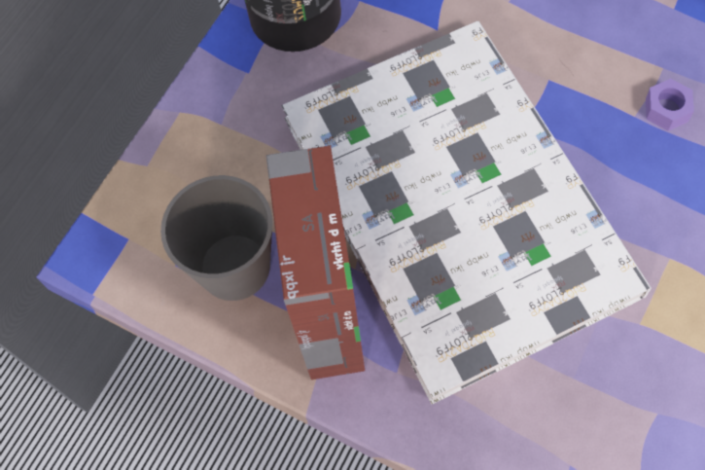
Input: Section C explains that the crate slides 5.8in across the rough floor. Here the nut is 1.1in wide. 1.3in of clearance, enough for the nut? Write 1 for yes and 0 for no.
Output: 1
